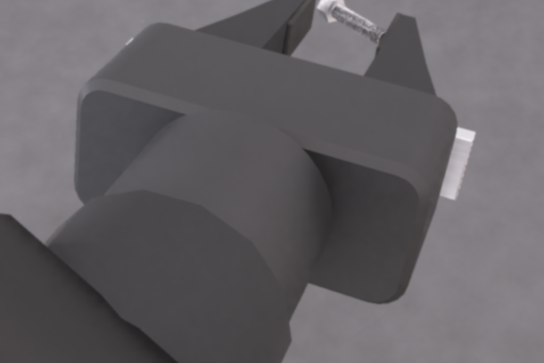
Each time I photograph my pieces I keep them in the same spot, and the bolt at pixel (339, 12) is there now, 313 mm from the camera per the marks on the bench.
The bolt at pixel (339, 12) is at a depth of 313 mm.
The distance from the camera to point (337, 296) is 1174 mm.
